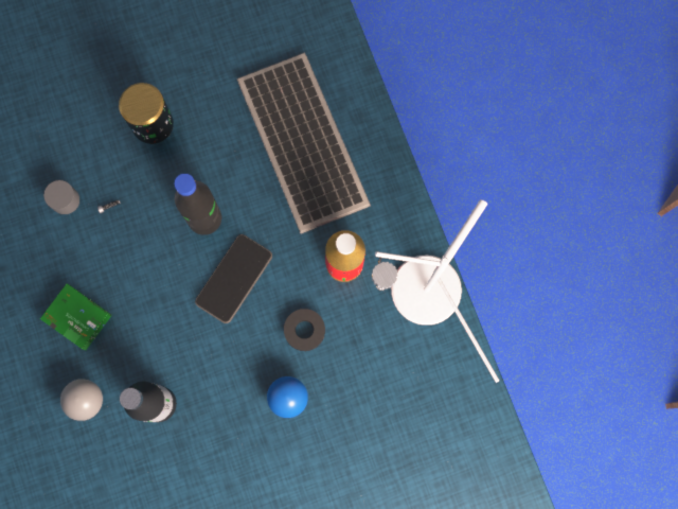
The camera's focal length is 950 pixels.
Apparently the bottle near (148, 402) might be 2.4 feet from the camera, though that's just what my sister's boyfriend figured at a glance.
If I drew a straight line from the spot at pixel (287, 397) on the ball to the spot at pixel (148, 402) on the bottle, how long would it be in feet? 0.8 feet
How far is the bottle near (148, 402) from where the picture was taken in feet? 4.7 feet
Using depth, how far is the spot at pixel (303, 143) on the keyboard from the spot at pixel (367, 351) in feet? 1.2 feet
